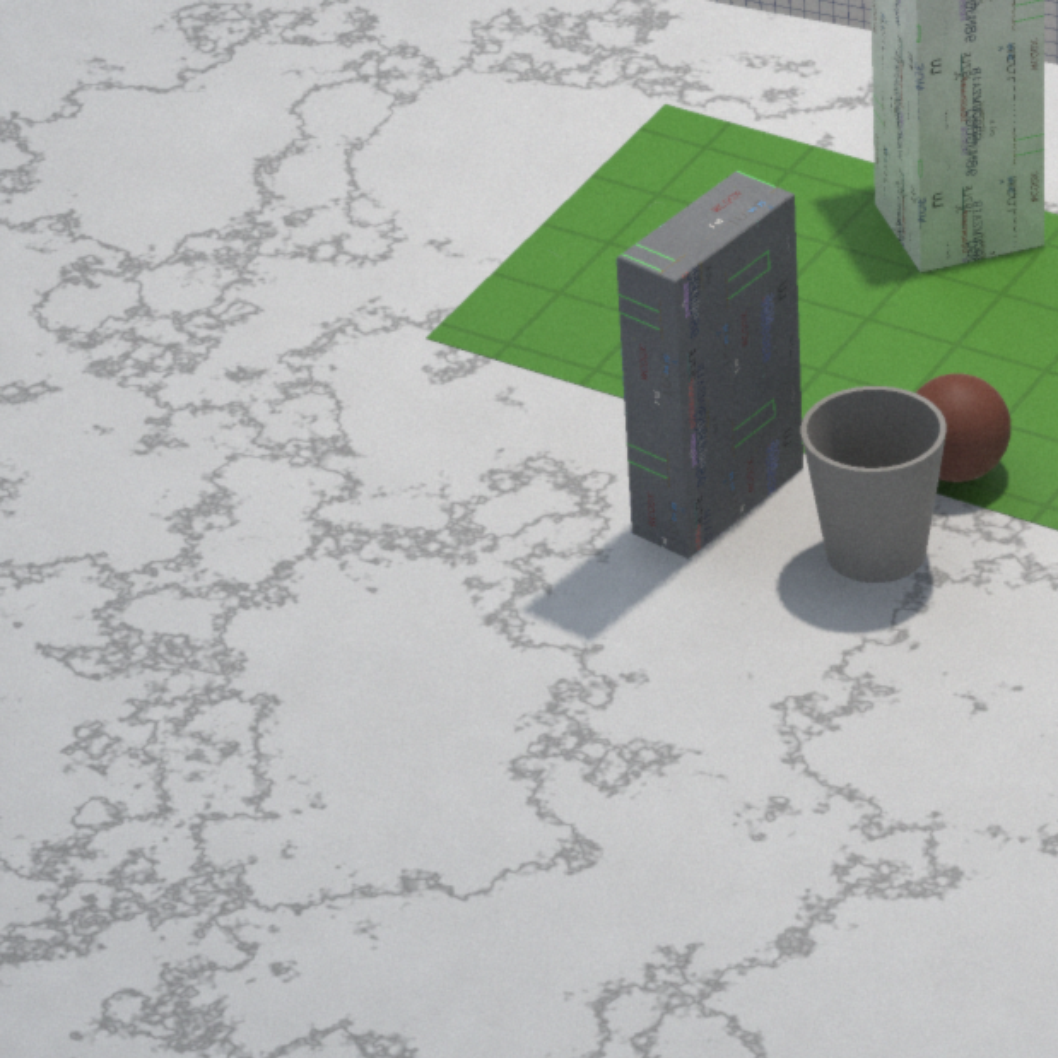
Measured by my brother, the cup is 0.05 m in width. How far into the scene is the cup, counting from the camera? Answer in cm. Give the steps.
Physical size = 5.0 cm (given)
Opposite edges: (811, 474), (936, 494)
Apparent size = √((936 − 811)² + (494 − 474)²) = 127 px
Focal length ≈ 5580 px
Distance from the camera = focal length × physical size ÷ apparent size = 5580 × 5.0 ÷ 127 = 219.7 cm
